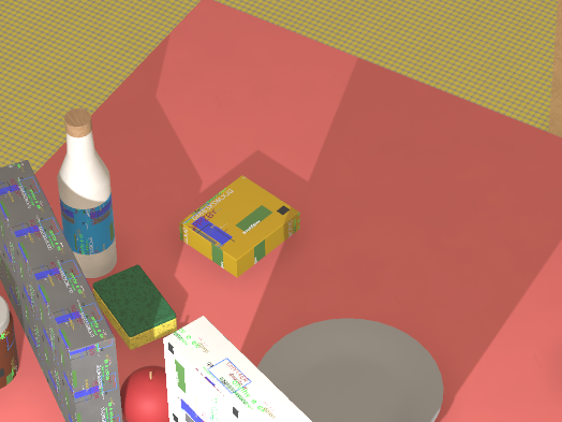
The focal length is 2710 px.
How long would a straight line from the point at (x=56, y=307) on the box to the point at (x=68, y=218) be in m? 0.2 meters
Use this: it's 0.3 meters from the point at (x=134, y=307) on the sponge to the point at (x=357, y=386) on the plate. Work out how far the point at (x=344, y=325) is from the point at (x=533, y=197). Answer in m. 0.3 meters
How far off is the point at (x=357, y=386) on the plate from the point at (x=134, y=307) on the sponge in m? 0.3 meters
